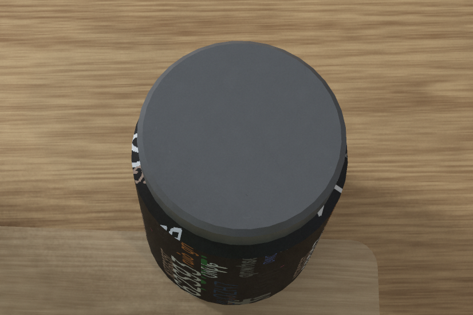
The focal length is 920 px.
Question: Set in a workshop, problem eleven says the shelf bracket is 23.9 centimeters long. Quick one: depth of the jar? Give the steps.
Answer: Actual size ≈ 7.4 cm
Edge pixels: (133, 138), (335, 205)
Apparent size = √((335 − 133)² + (205 − 138)²) = 213 px
Depth = focal length × actual size ÷ apparent size = 920 × 7.4 ÷ 213 = 32.0 cm
